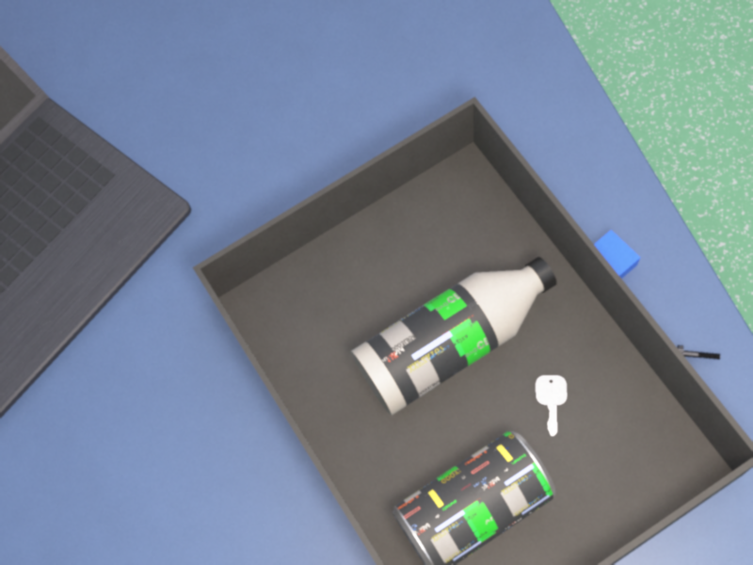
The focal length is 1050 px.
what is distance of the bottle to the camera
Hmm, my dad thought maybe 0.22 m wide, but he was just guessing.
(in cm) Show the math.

True span ~ 6.4 cm
Edge pixels: (439, 295), (479, 358)
Span in the image = sqrt((479 - 439)**2 + (358 - 295)**2) = 75 px
Distance = focal length * true span / span in the image = 1050 * 6.4 / 75 = 89.6 cm
